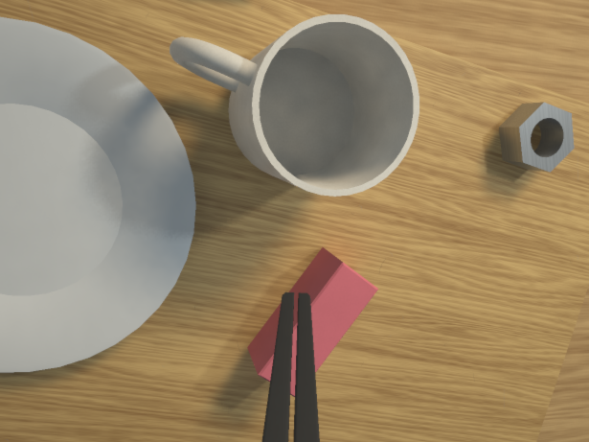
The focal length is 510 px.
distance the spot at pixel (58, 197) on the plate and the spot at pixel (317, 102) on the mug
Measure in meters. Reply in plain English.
The segment joining the spot at pixel (58, 197) on the plate and the spot at pixel (317, 102) on the mug has a length of 0.151 m.
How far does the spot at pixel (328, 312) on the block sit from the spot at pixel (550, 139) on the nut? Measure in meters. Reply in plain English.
The direct distance between the spot at pixel (550, 139) on the nut and the spot at pixel (328, 312) on the block works out to 0.188 m.
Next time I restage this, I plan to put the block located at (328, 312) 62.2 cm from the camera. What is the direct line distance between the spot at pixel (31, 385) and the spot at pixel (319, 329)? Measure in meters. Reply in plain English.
Straight-line distance, the spot at pixel (31, 385) to the spot at pixel (319, 329): 0.166 m.
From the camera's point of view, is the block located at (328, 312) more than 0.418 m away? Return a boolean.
False
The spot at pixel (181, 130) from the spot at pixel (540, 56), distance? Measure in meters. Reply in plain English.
The 3D distance between the spot at pixel (181, 130) and the spot at pixel (540, 56) comes to 0.236 m.
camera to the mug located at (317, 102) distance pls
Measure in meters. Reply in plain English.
The camera depth at the mug located at (317, 102) is 0.296 m.
